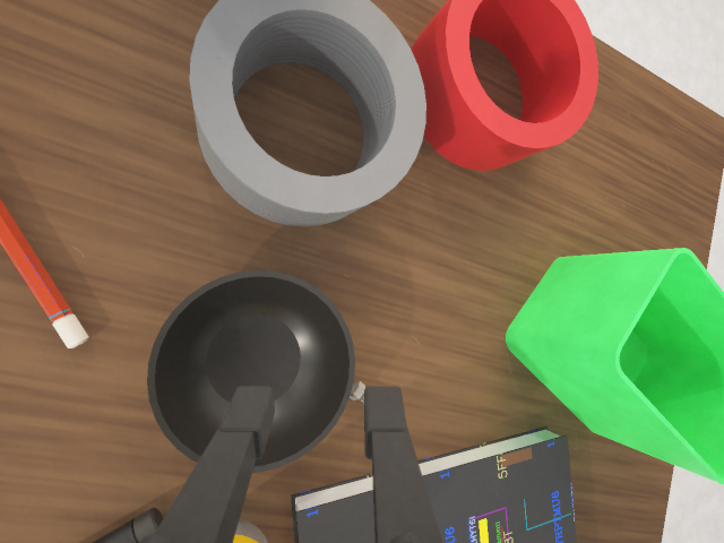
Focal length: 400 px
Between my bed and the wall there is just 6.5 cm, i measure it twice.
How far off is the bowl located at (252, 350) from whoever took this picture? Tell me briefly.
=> The camera is separated from the bowl located at (252, 350) by 21.4 cm.
